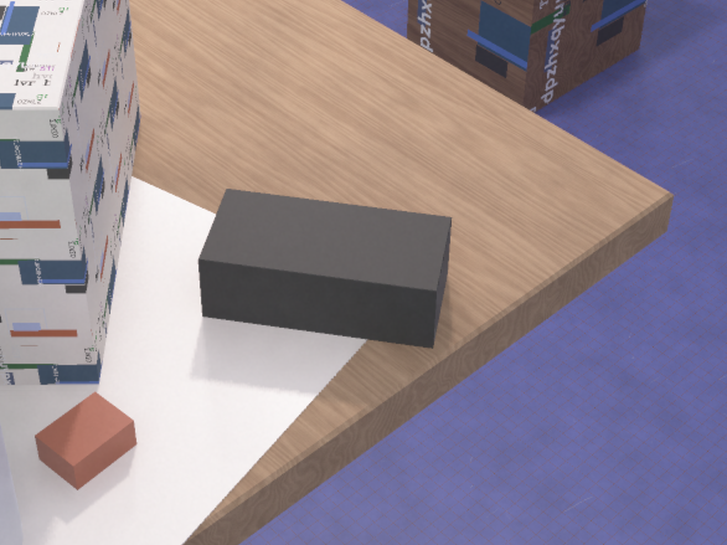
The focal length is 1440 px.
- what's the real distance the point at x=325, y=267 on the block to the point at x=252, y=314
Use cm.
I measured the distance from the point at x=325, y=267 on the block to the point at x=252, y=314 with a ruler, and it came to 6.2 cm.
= 6.2
